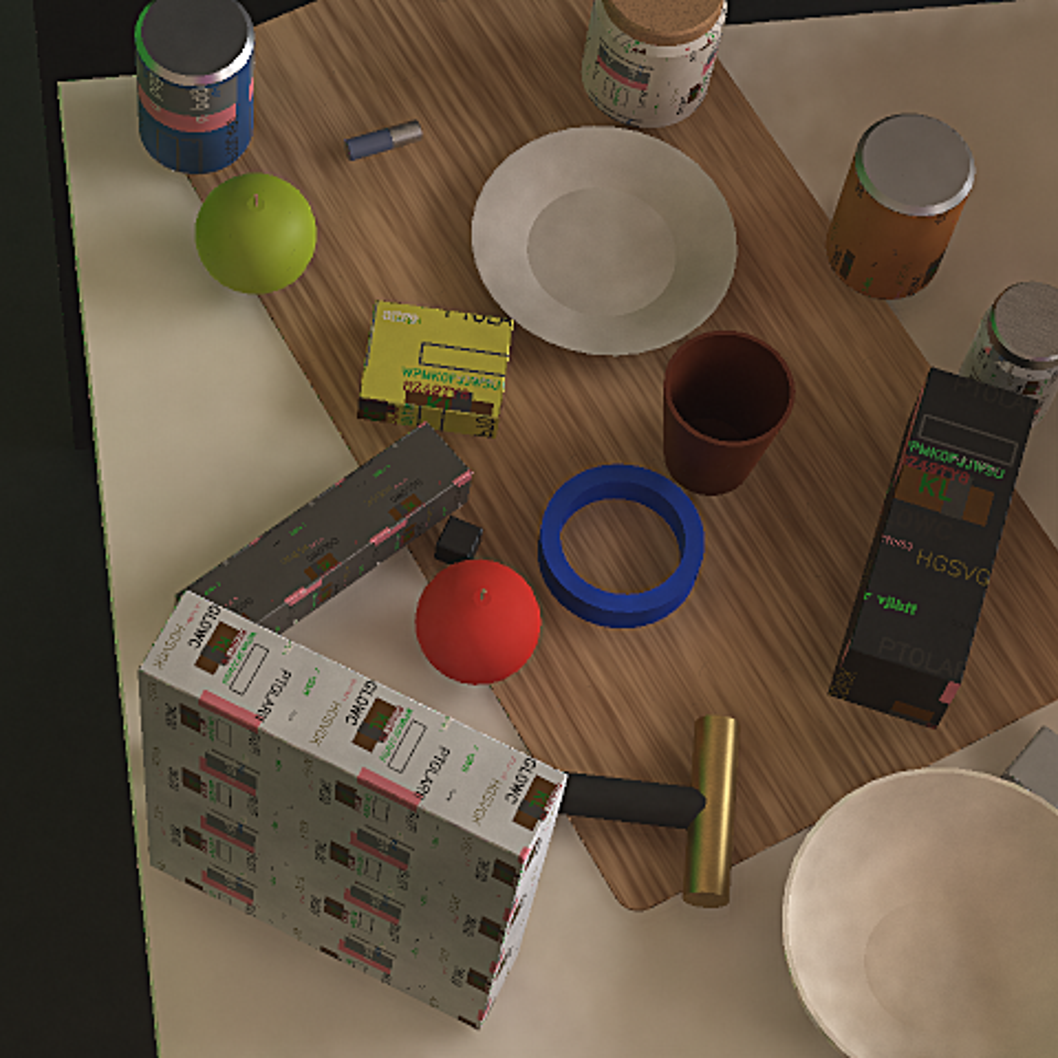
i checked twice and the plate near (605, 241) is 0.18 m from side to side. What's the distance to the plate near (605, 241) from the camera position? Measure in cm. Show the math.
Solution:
Real size ≈ 18.0 cm (given)
Edge pixels: (472, 240), (735, 240)
Size in pixels = 735 - 472 = 263 px
Focal length ≈ 3070 px
Depth = focal length · real size / size in pixels = 3070 · 18.0 / 263 = 210.1 cm
